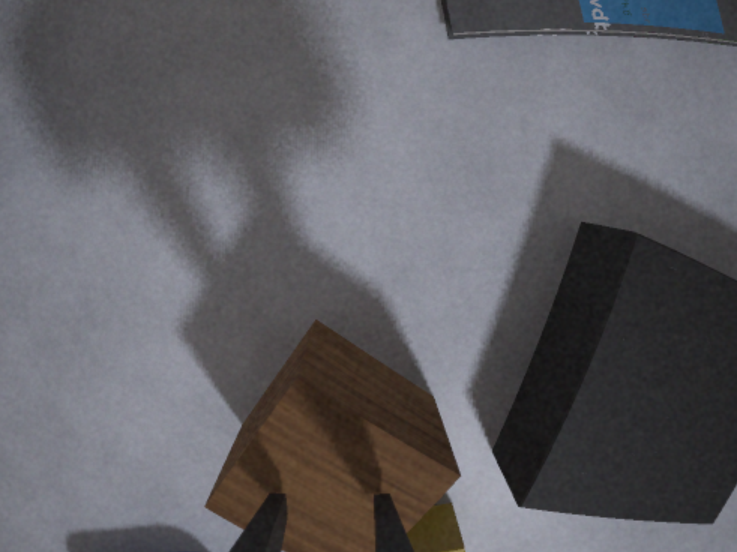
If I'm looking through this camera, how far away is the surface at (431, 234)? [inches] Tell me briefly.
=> Roughly 7.1 inches.
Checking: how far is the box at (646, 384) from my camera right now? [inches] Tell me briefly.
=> It's about 5.8 inches away.
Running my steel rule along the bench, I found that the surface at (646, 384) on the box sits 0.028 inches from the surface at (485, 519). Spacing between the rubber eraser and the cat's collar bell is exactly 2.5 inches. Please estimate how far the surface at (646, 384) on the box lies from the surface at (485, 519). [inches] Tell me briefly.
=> I think there's been a mix-up: it looks like 4.3 inches, not 0.028 inches.
